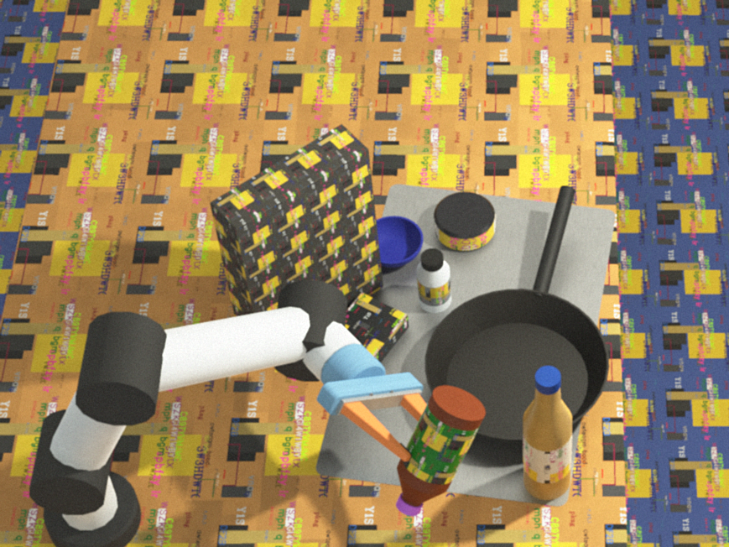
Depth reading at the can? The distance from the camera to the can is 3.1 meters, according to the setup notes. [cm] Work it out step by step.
Distance = 310.0 cm (your figure)
There's nothing to calculate: the depth is 310.0 cm.
